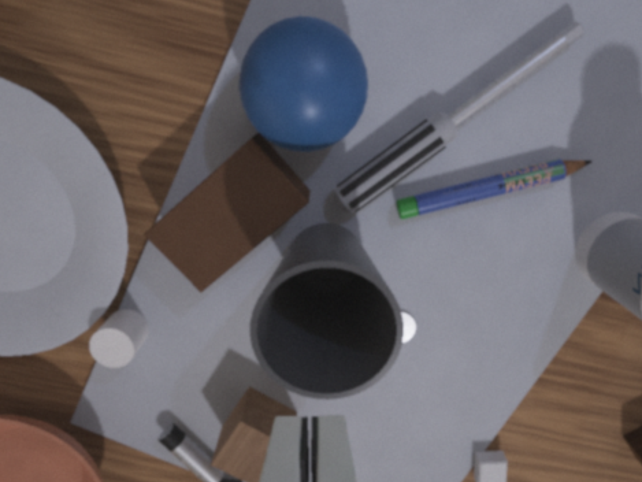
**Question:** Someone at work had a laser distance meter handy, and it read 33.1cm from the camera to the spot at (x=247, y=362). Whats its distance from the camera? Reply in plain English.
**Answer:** According to the information above, 33.1cm.

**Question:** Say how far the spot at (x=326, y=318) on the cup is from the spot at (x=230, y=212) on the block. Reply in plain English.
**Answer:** 7.9cm

